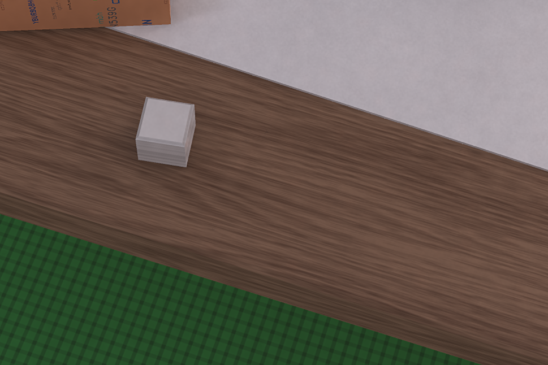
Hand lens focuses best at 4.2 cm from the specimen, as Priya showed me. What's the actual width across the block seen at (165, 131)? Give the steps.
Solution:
Depth ≈ 57.2 cm
Edges: (138, 127), (192, 136)
Size in the image = √((192 − 138)² + (136 − 127)²) = 55 px
Focal length ≈ 1330 px
Physical size = depth × size in the image ÷ focal length = 57.2 × 55 ÷ 1330 = 2.4 cm
